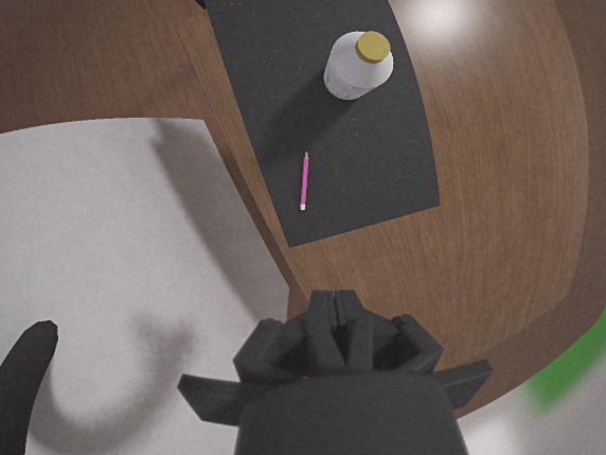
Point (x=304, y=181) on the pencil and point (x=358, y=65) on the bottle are 196 mm apart.
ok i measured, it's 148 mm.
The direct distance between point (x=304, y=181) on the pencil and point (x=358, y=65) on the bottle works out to 148 mm.
